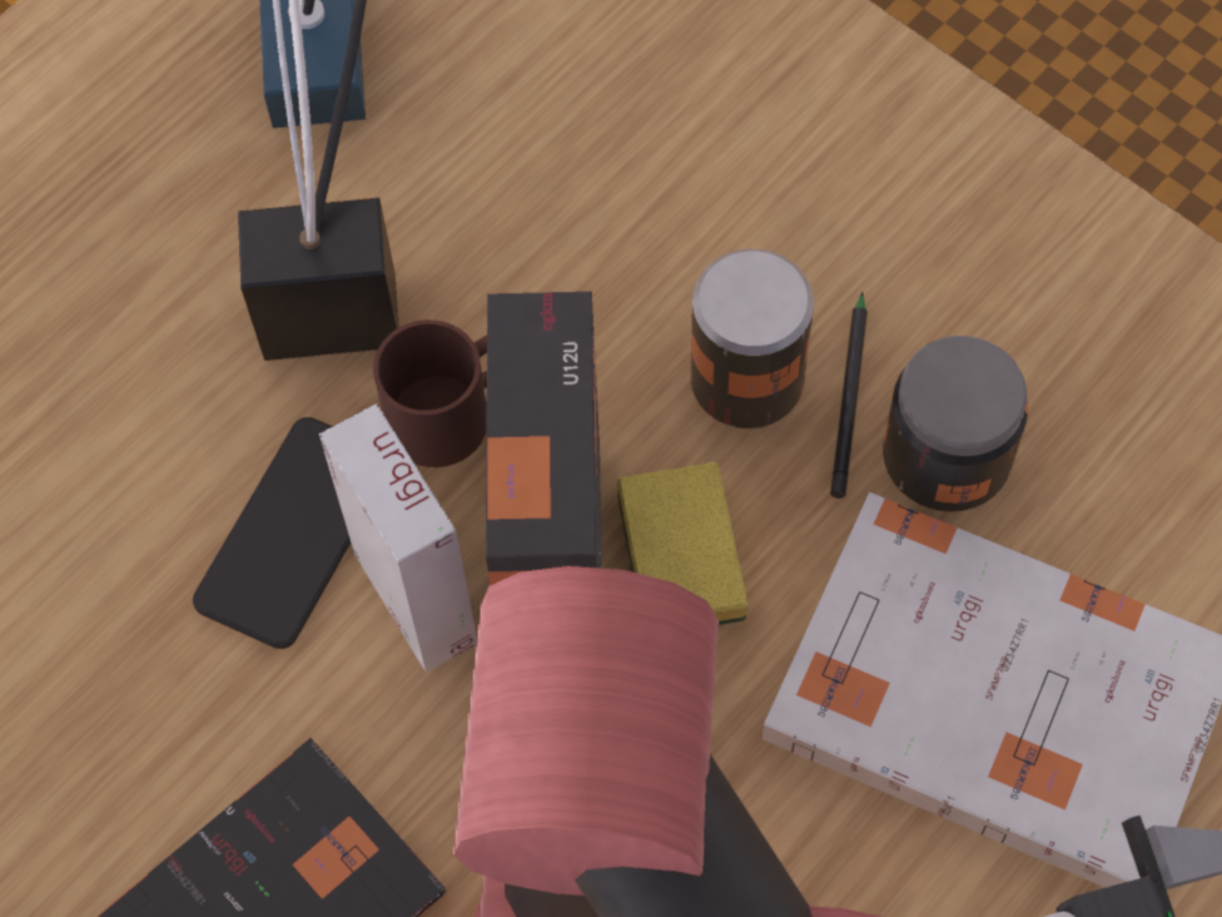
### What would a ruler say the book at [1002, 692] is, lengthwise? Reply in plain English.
Along its longest axis, the book at [1002, 692] measures 0.24m.

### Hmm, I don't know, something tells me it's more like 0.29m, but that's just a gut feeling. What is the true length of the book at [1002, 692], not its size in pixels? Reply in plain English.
The longest visible dimension of the book at [1002, 692] is 0.24m.

